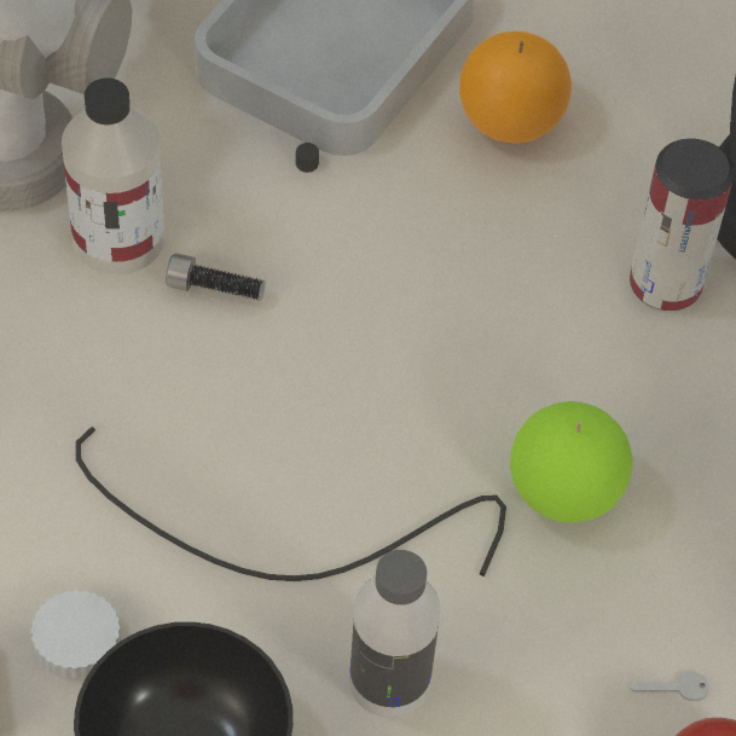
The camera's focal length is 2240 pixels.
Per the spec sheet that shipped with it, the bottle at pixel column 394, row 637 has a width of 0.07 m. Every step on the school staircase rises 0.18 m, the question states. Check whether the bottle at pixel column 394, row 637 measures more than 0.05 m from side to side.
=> yes
